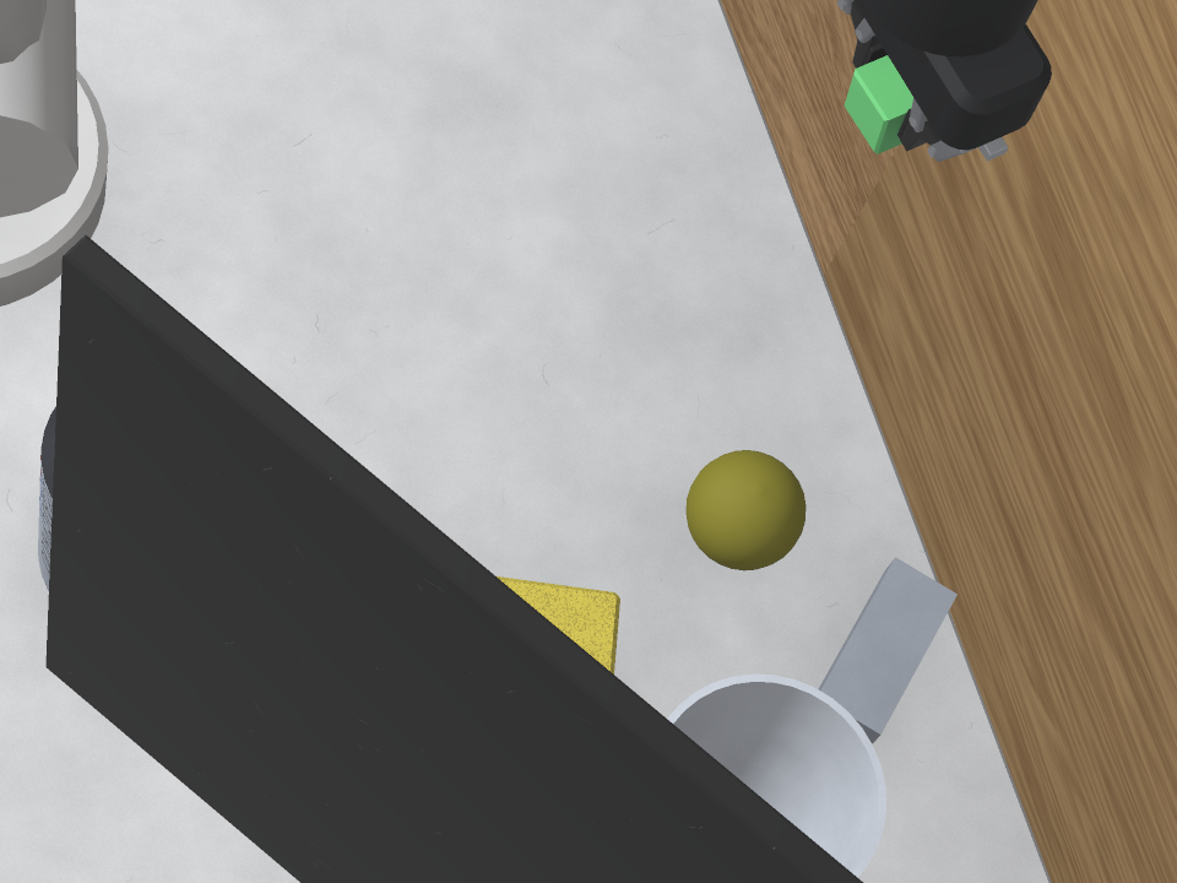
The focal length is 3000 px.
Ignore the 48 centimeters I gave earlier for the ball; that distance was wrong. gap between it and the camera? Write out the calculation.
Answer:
True size ≈ 4.8 cm
Edges: (704, 552), (788, 468)
Apparent size = √((788 − 704)² + (552 − 468)²) = 119 px
Depth = focal length × true size ÷ apparent size = 3000 × 4.8 ÷ 119 = 121.0 cm
